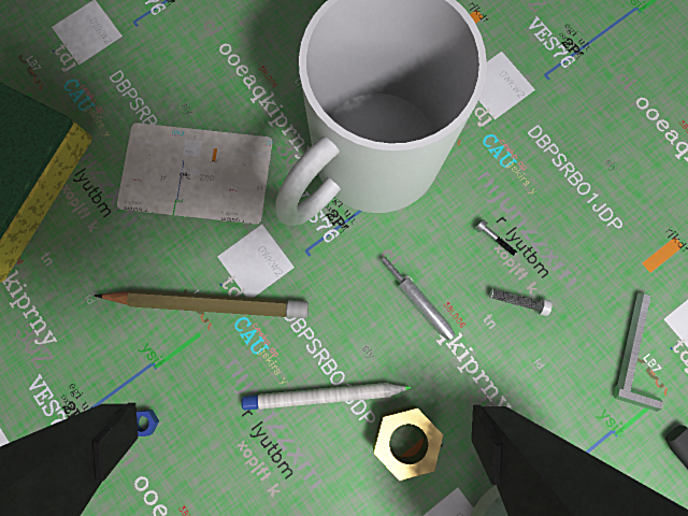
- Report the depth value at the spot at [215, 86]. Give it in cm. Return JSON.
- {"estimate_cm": 31.3}
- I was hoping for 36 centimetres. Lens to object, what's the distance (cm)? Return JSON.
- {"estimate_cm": 31.3}
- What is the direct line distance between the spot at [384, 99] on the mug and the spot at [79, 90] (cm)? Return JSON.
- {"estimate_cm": 18.7}
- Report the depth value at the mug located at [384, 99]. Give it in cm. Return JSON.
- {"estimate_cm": 30.7}
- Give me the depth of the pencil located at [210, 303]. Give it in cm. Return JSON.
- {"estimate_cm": 28.2}
